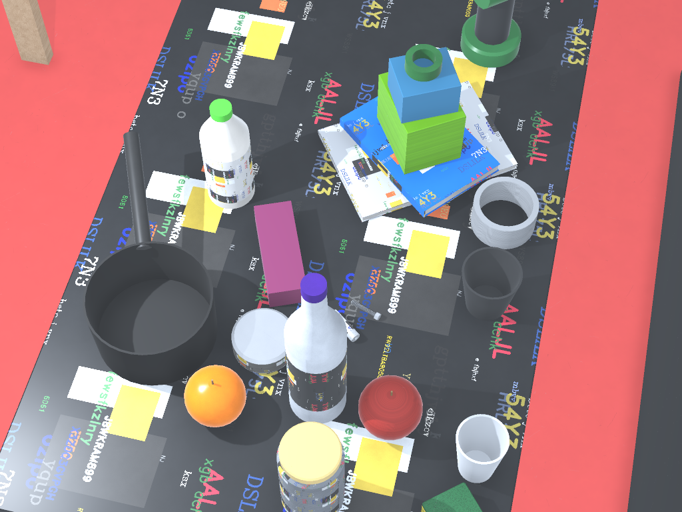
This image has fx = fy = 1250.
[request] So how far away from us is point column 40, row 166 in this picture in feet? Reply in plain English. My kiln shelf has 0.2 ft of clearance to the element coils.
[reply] Roughly 9.8 ft.
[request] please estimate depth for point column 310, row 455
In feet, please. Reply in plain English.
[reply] It's 4.8 ft away.
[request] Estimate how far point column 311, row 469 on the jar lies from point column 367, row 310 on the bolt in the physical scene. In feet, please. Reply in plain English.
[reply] It comes to 1.1 ft.
